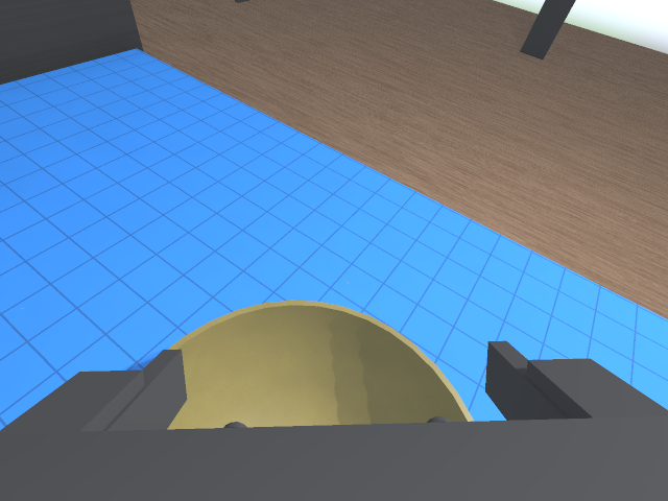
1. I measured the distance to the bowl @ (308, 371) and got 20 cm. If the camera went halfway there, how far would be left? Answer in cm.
10 cm
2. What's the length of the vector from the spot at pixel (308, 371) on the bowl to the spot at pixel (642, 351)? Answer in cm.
25.5 cm
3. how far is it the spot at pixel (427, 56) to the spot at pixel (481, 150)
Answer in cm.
105 cm
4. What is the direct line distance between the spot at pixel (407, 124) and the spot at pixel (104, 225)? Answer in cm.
159.6 cm
